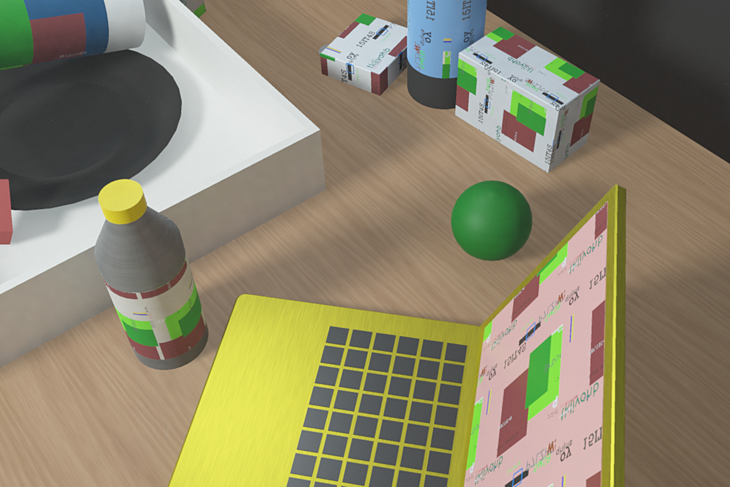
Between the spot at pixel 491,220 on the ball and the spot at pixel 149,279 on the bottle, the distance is 10.9 inches.
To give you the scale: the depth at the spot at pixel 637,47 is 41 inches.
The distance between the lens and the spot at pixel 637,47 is 41 inches.
